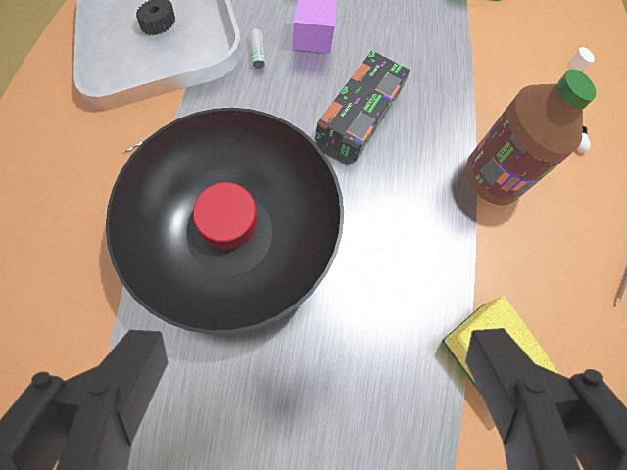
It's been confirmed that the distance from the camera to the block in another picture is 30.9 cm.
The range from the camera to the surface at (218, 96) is 43.1 cm.
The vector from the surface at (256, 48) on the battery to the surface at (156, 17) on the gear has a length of 13 cm.
